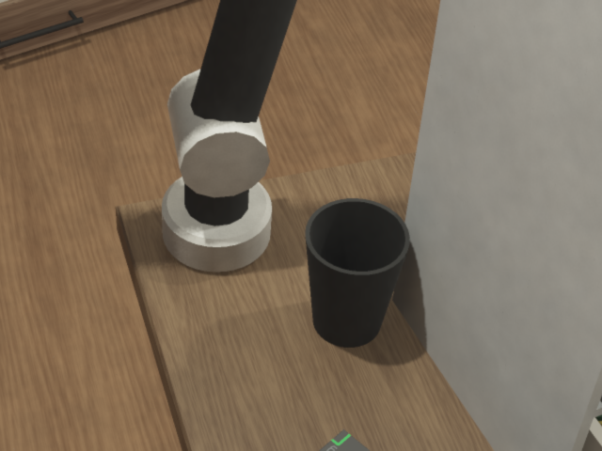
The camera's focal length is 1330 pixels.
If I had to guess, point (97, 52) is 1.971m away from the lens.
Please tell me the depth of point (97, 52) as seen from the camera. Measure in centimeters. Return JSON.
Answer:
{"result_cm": 241.4}
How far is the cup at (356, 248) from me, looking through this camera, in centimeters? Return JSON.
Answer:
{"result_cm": 93.7}
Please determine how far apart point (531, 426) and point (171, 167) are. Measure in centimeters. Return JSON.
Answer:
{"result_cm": 145.6}
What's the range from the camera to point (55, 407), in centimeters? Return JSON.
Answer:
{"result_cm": 187.4}
